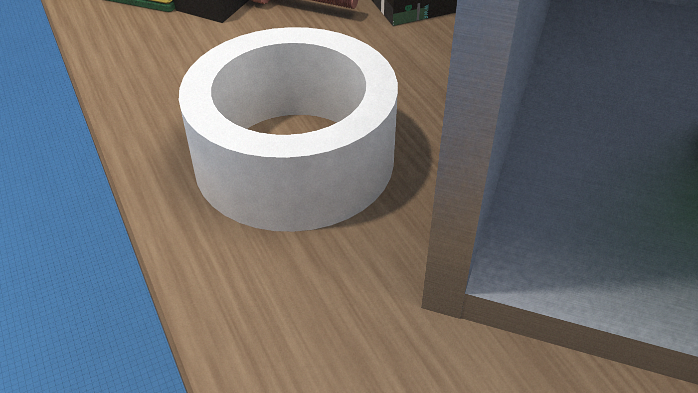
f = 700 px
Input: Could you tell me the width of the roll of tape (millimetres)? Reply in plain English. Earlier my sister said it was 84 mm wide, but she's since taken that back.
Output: The physical width of the roll of tape comes out to 100 mm.
